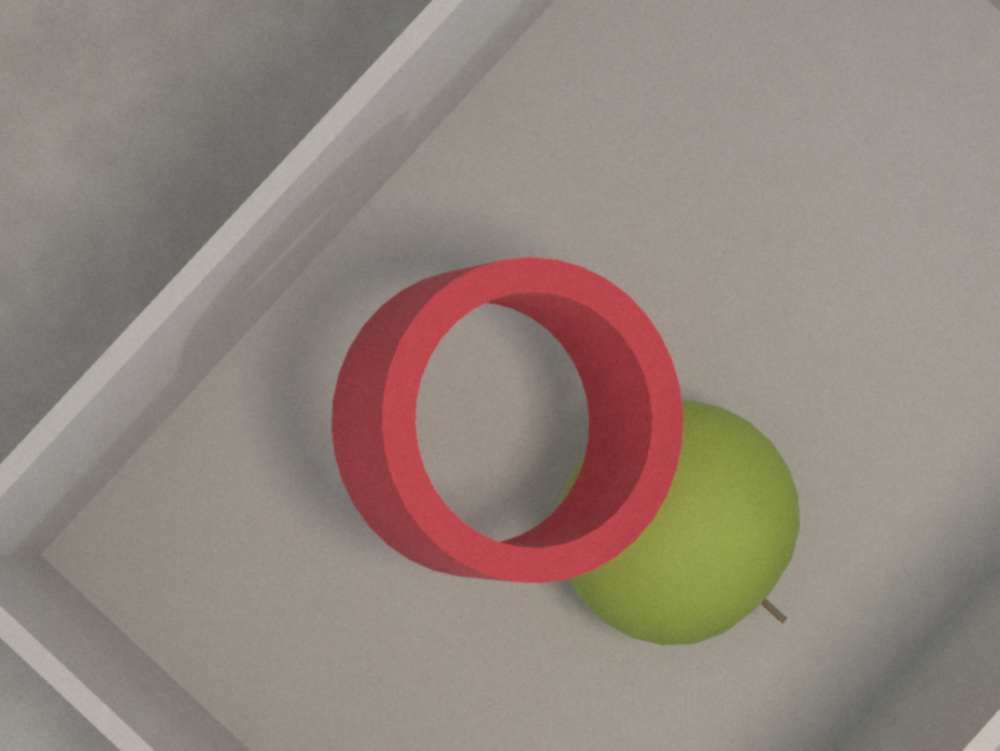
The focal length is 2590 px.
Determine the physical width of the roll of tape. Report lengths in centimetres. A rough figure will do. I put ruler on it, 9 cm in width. I'll go with the given 9 cm.
